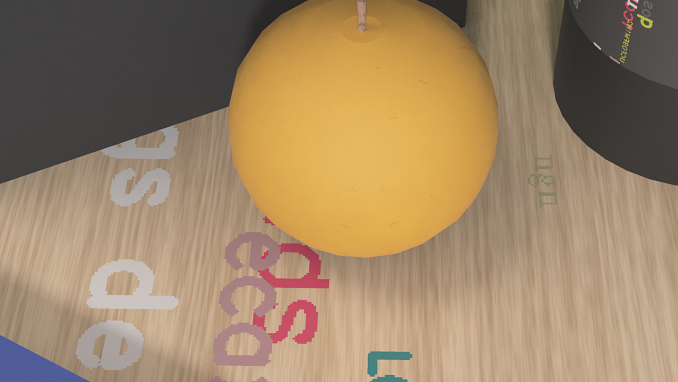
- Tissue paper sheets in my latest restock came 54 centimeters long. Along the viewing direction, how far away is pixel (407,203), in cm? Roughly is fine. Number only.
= 32
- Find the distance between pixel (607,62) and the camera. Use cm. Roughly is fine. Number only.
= 36
